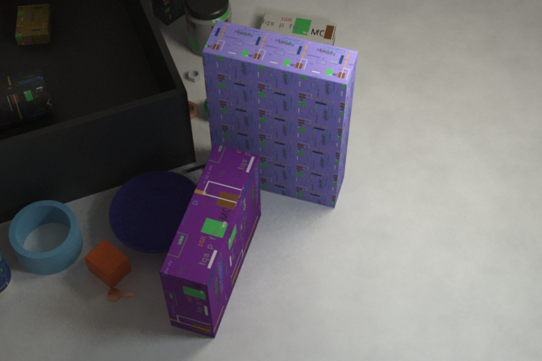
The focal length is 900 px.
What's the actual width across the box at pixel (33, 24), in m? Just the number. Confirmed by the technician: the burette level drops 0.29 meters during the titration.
0.06
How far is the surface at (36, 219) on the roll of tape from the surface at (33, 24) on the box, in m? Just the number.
0.38
